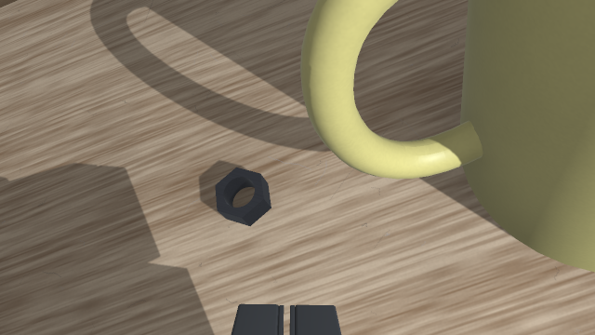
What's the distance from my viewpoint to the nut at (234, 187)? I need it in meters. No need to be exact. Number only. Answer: 0.17
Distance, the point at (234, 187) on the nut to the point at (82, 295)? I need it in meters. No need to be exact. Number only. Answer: 0.06
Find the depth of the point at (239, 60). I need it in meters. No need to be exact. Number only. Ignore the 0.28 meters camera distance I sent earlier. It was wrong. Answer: 0.2
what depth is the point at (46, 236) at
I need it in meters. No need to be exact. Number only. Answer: 0.19
